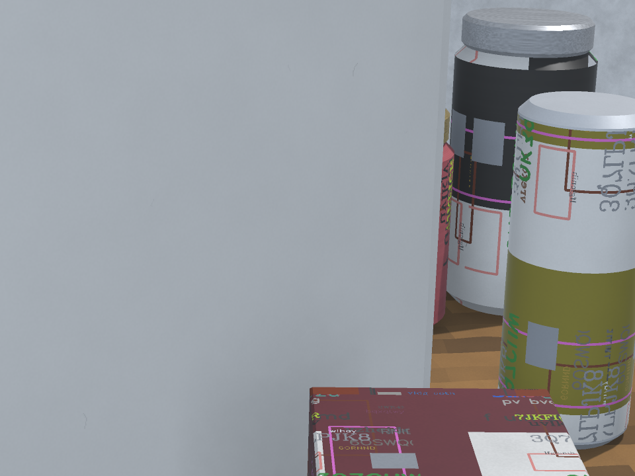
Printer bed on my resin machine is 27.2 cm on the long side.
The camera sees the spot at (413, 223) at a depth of 44.8 cm.
